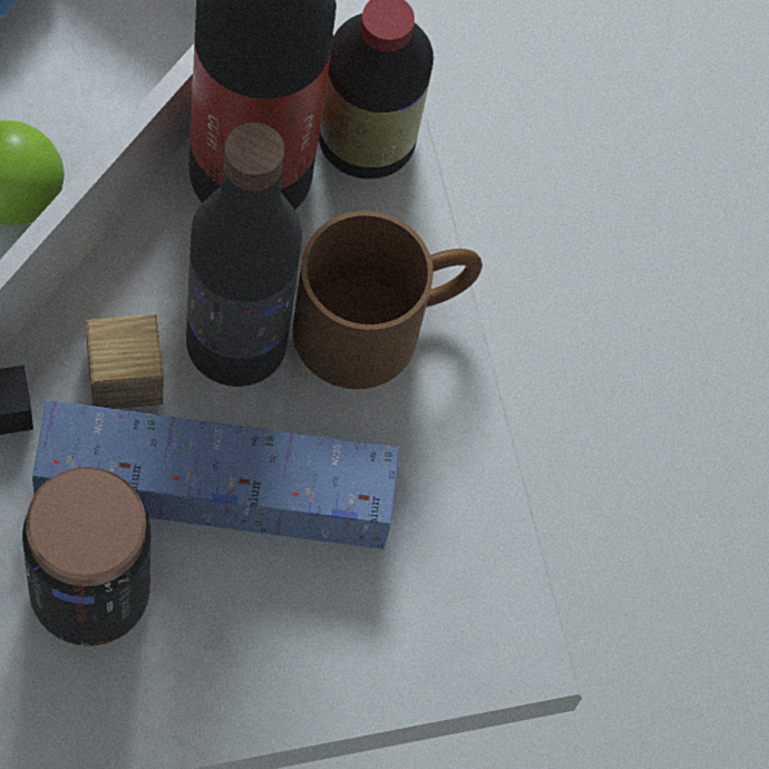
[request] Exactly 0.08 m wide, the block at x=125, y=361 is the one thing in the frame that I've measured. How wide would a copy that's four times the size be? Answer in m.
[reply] Going by the figure you gave, it's 0.32 m.
